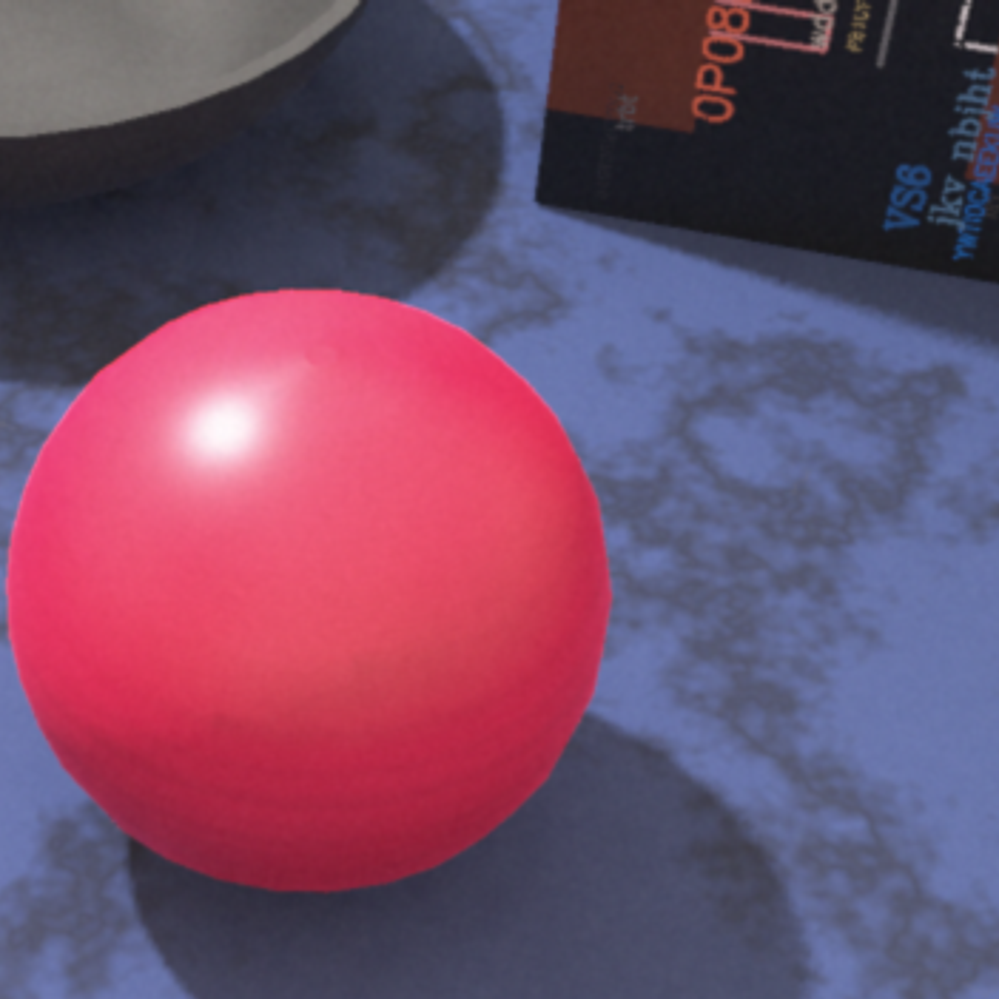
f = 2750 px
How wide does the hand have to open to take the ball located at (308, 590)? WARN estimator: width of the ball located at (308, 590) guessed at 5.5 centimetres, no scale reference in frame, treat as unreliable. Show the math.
Distance from the camera ≈ 29.4 cm
Endpoints: (9, 590), (610, 590)
Span in the image = 610 − 9 = 601 px
Physical span = distance from the camera × span in the image ÷ focal length = 29.4 × 601 ÷ 2750 = 6.4 cm
